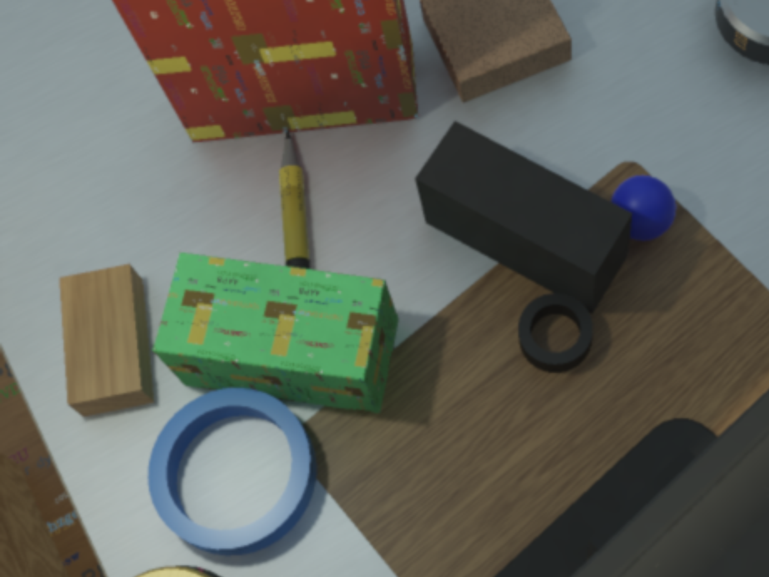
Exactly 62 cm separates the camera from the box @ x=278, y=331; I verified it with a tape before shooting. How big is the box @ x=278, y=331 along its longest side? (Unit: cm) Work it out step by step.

Depth ≈ 62.0 cm, as given
Opposite edges: (162, 315), (391, 347)
Size in pixels = √((391 - 162)² + (347 - 315)²) = 231 px
Focal length ≈ 1330 px
Physical size = depth · size in pixels / focal length = 62.0 · 231 / 1330 = 10.8 cm
